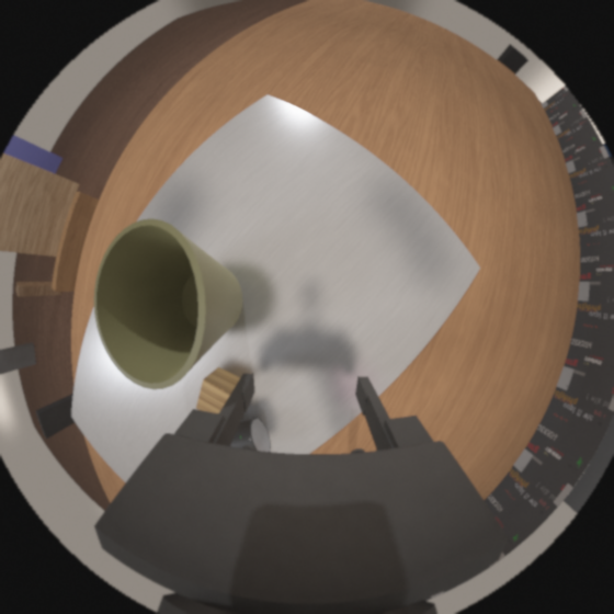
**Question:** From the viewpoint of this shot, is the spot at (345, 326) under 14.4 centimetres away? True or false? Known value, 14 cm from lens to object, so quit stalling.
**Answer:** True

